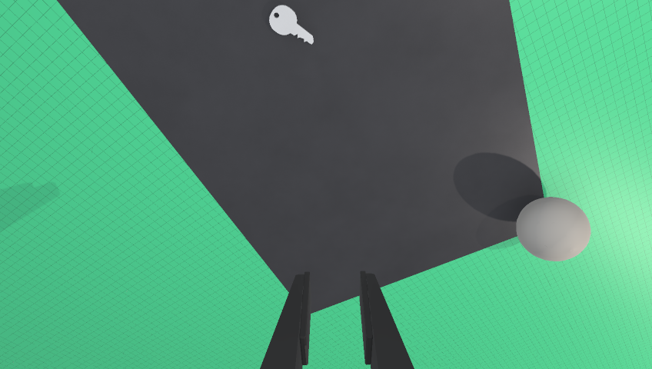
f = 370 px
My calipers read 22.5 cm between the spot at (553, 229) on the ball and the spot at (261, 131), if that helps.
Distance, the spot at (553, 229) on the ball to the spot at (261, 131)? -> Between the spot at (553, 229) on the ball and the spot at (261, 131), the distance is 22.5 cm.
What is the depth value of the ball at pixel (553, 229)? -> The range from the camera to the ball at pixel (553, 229) is 27.6 cm.
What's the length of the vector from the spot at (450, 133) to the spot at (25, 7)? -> The segment joining the spot at (450, 133) and the spot at (25, 7) has a length of 27.7 cm.
